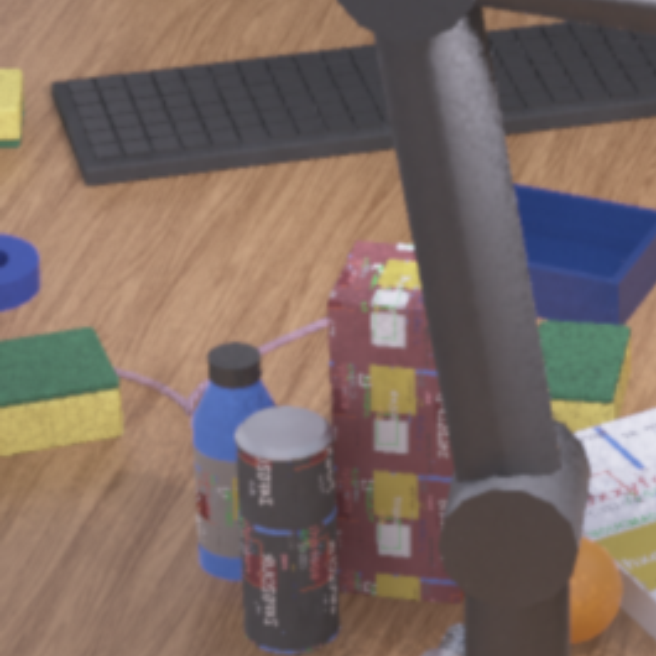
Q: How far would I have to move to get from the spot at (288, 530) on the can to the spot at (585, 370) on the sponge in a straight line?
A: 0.31 m
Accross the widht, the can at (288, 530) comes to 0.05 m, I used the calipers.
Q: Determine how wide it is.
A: 0.05 m
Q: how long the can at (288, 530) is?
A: 0.14 m
